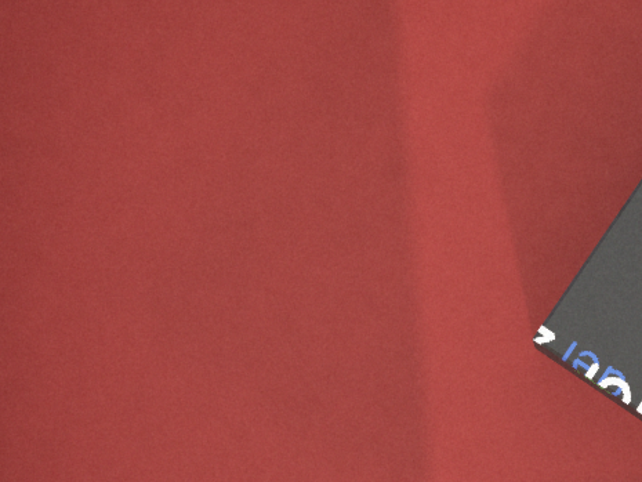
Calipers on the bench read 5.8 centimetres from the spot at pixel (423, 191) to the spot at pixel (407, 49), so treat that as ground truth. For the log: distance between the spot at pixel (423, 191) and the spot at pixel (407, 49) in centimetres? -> 5.8 centimetres
